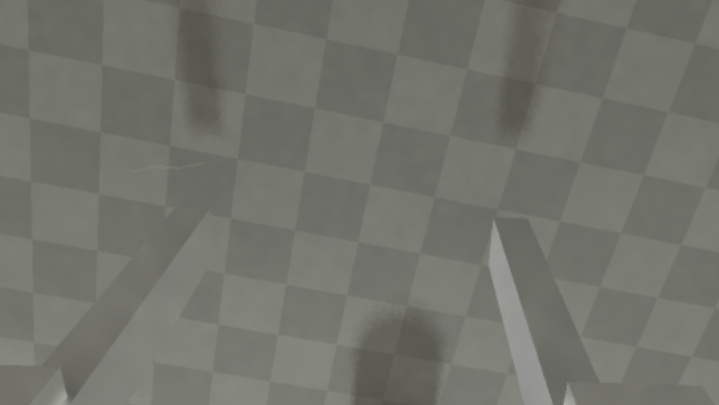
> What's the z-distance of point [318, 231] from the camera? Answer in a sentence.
I'd say 15.5cm.
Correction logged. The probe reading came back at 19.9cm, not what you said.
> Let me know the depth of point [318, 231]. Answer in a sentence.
It's 19.9cm.
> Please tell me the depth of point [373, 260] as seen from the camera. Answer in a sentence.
It's 20.2cm away.
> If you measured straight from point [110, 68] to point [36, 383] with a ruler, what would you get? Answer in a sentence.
It comes to 10.8cm.
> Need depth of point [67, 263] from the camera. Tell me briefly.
21cm.
